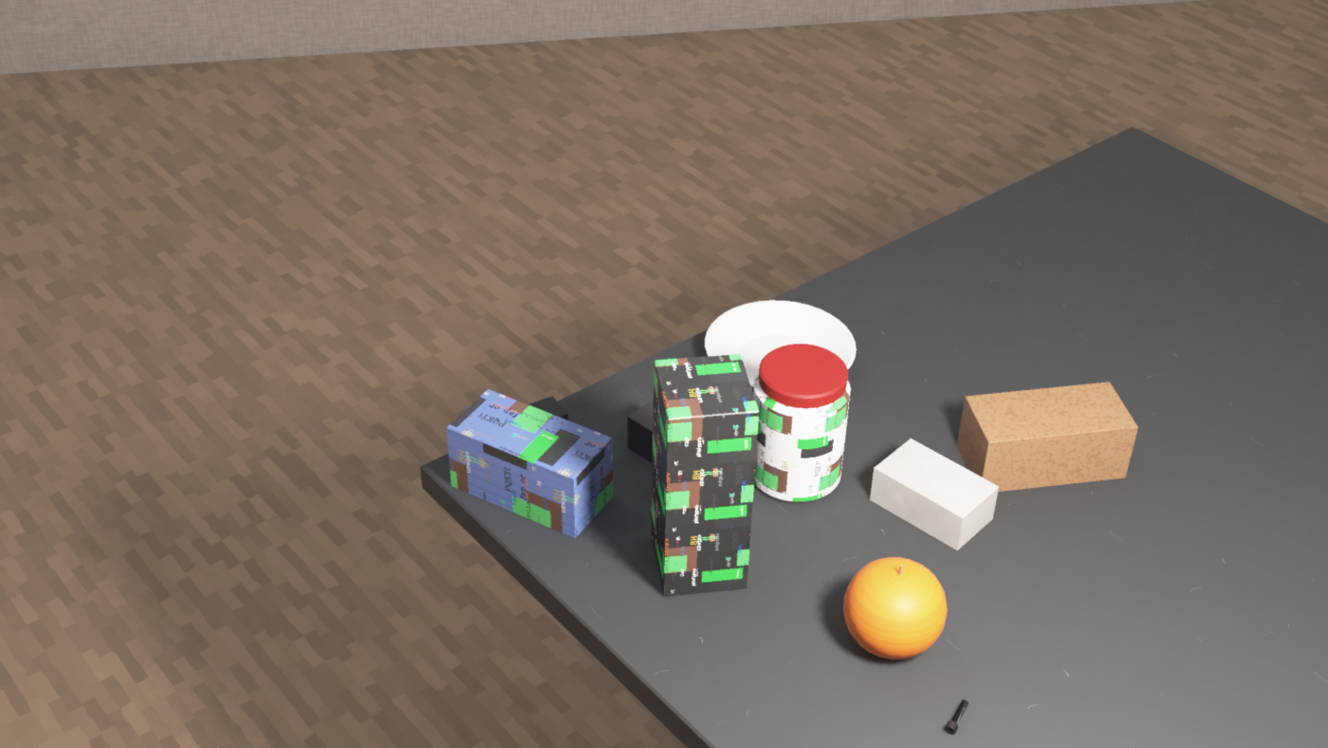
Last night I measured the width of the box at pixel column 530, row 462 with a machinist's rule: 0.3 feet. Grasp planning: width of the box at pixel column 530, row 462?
0.3 feet.
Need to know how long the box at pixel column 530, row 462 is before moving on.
0.5 feet.
